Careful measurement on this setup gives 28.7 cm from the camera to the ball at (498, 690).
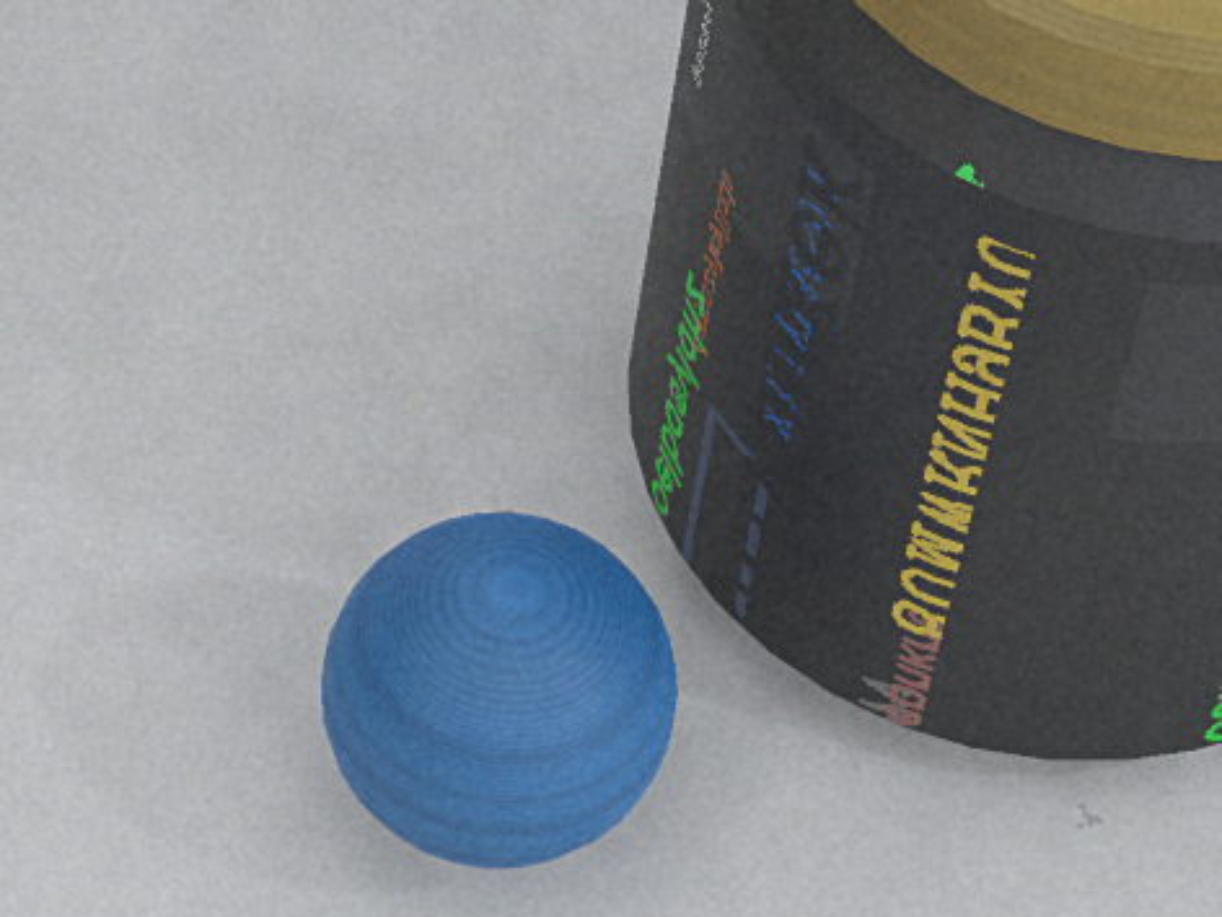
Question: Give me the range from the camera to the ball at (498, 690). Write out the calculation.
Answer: Depth: about 28.7 cm (from the question)
Answer: 28.7 cm
